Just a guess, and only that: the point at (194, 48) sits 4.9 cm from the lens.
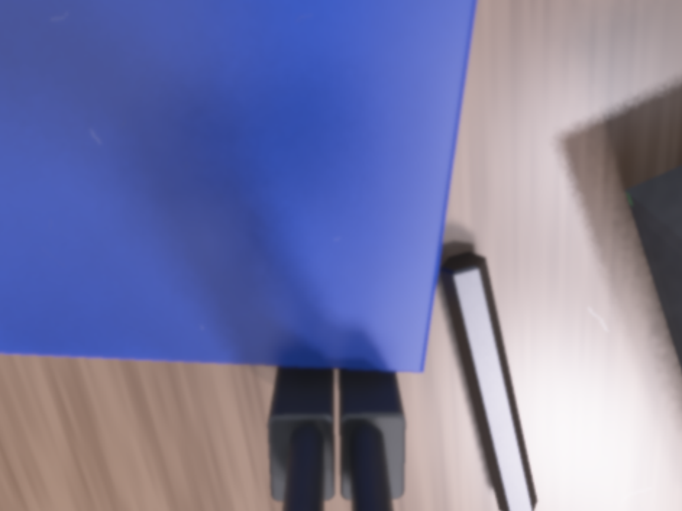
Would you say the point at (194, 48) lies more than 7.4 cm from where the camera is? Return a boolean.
True
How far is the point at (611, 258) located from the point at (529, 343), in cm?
2.3 cm
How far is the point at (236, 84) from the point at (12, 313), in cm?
5 cm
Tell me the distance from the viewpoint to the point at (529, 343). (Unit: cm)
14 cm
